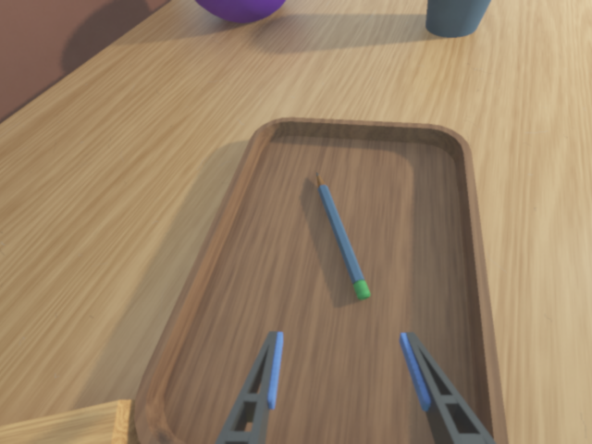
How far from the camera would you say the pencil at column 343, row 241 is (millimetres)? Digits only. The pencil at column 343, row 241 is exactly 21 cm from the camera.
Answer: 210
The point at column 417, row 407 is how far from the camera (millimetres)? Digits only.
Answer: 156
